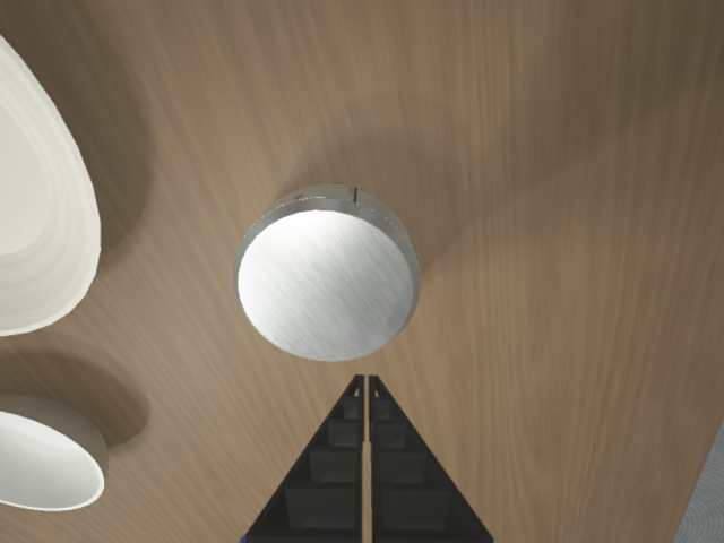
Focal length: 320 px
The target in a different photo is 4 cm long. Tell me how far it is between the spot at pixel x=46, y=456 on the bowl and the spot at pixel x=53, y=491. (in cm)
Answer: about 2.6 cm
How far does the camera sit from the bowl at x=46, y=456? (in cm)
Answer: about 24.3 cm
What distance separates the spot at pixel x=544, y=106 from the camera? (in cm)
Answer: about 13.8 cm
